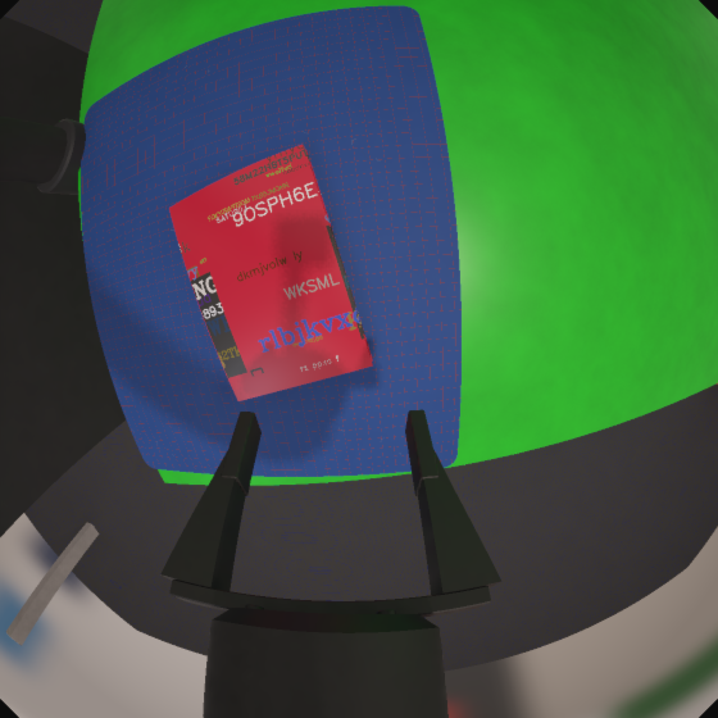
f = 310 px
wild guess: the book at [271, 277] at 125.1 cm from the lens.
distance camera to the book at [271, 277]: 21.5 cm
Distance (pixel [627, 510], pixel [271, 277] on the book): 229.8 cm
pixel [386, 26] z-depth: 14.9 cm
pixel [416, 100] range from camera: 17.6 cm
